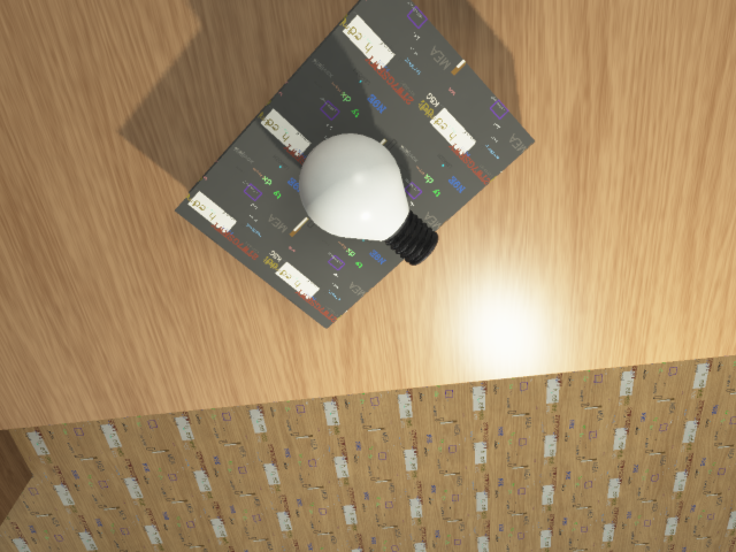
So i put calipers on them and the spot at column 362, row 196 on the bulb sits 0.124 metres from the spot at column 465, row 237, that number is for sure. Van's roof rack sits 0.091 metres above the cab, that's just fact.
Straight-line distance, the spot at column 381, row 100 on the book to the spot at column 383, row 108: 0.004 metres.
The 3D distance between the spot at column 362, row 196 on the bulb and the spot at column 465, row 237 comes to 0.124 metres.
